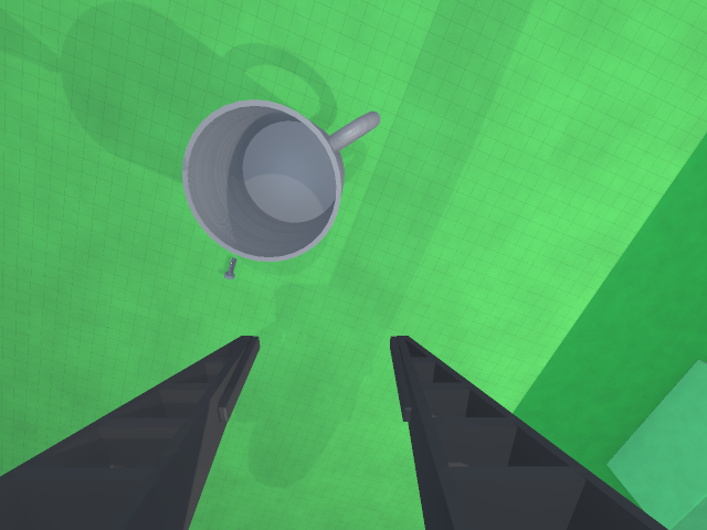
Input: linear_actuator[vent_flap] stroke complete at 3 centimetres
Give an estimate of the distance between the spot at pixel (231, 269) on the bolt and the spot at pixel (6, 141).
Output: Roughly 21.3 centimetres
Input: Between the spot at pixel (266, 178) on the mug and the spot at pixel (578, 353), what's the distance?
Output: Roughly 146.1 centimetres
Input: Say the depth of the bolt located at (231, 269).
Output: Roughly 30.9 centimetres
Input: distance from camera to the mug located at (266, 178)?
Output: Roughly 28.2 centimetres
